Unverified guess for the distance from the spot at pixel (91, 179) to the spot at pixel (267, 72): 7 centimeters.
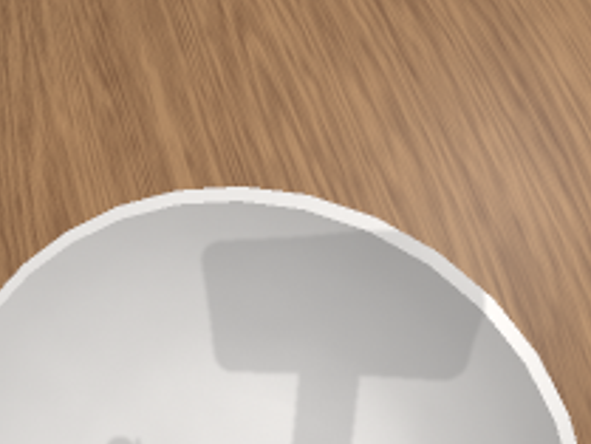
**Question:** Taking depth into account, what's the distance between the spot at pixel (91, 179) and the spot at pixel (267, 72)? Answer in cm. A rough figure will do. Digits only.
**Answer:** 6

